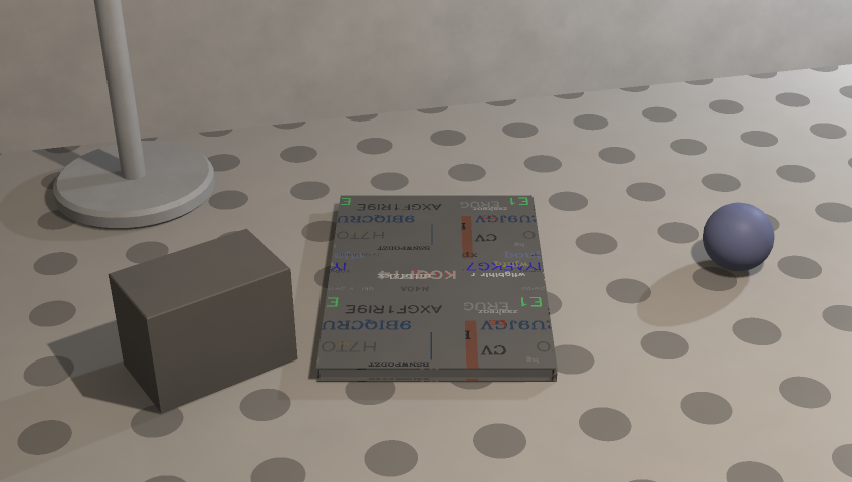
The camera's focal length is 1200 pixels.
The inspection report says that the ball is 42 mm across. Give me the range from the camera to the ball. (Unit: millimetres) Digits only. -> 729
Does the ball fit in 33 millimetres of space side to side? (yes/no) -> No.
